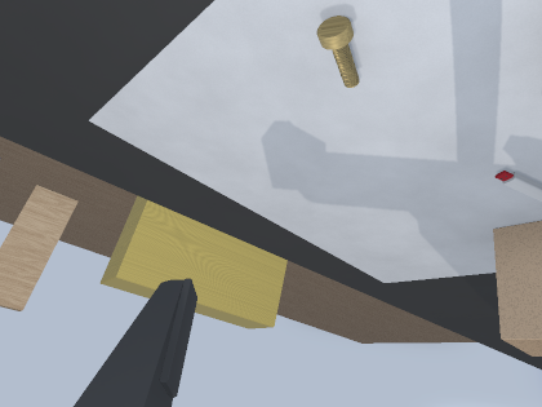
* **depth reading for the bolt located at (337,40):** 0.165 m
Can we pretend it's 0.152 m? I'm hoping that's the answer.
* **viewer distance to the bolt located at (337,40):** 0.165 m
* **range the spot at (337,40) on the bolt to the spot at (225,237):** 2.056 m
